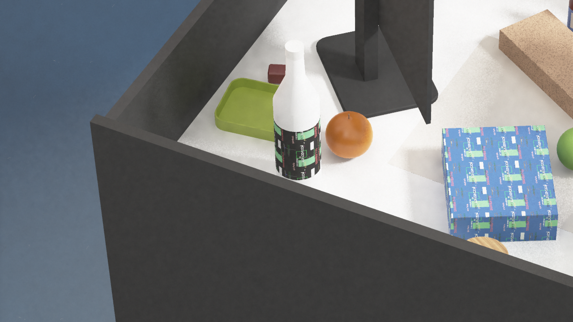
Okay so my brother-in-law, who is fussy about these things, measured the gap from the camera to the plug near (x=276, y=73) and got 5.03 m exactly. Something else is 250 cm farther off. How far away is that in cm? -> 753
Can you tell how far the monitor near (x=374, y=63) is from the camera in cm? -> 500
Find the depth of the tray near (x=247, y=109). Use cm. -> 499
